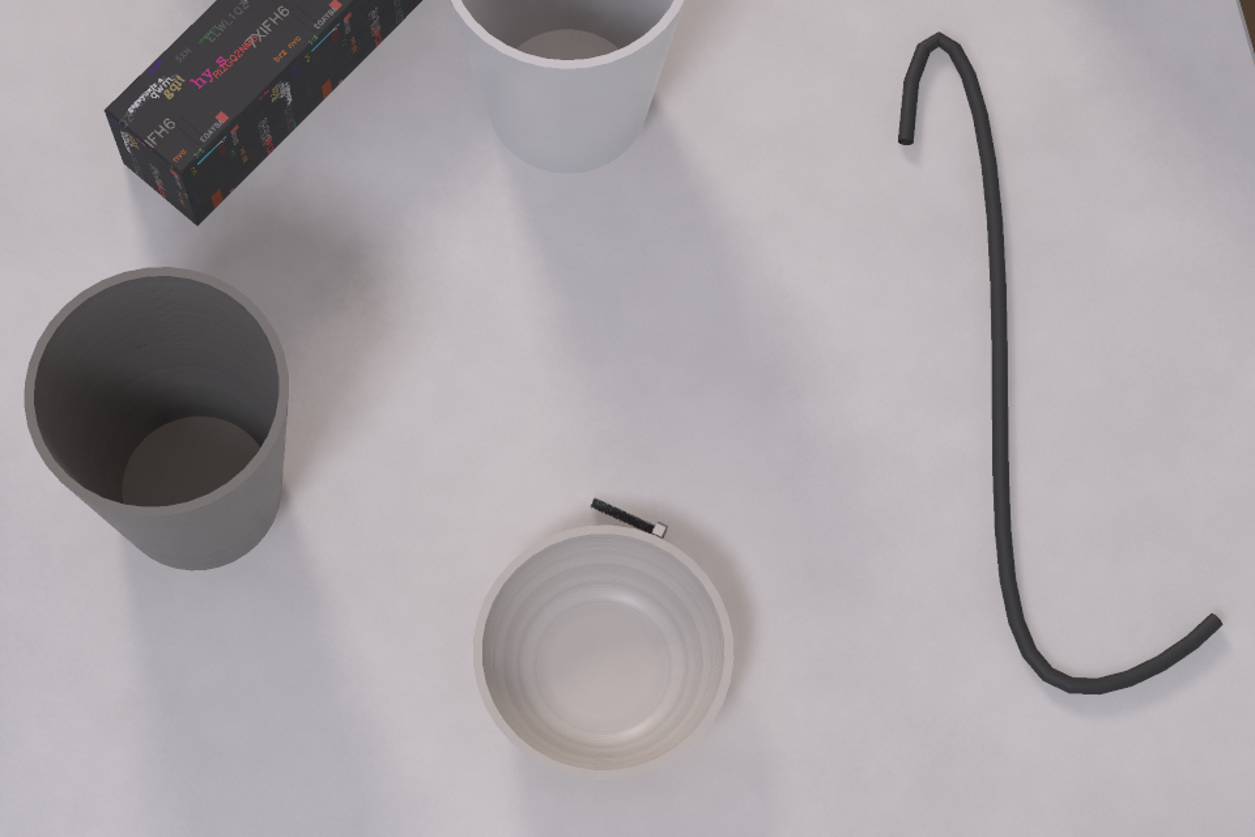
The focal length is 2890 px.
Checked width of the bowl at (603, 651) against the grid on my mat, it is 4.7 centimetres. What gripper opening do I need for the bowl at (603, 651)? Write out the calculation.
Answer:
Physical span ≈ 4.7 cm (given)
There's nothing to calculate: the width is 4.7 cm.
